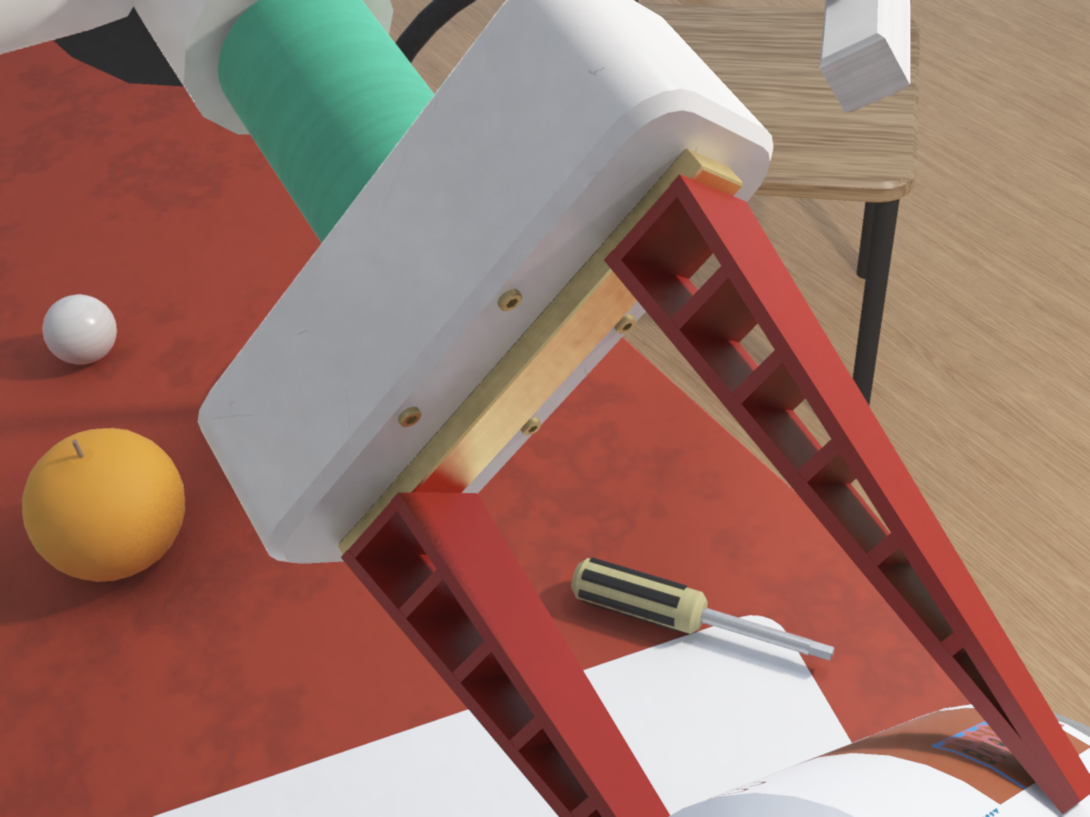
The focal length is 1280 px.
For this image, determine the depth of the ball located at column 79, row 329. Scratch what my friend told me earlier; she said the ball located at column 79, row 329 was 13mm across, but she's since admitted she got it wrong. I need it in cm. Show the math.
Physical size ≈ 3.9 cm
Opposite edges: (43, 329), (115, 329)
Size in pixels = 115 − 43 = 72 px
Distance = focal length × physical size / size in pixels = 1280 × 3.9 / 72 = 69.3 cm
